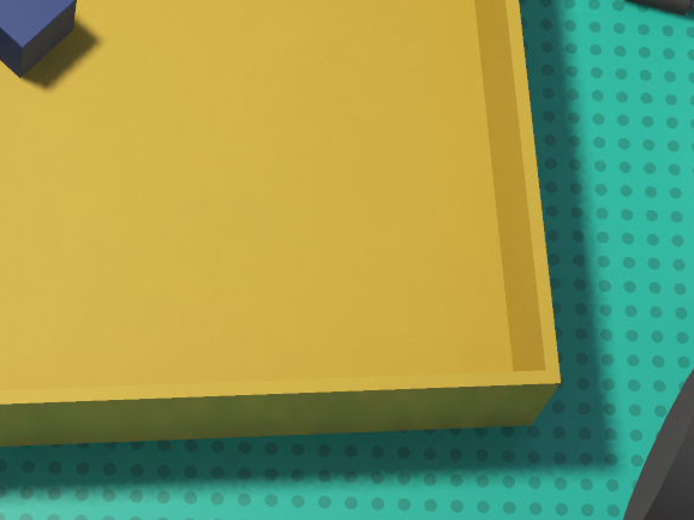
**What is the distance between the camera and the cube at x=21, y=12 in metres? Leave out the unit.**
1.48

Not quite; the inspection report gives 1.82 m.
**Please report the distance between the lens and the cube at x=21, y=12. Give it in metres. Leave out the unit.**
1.82

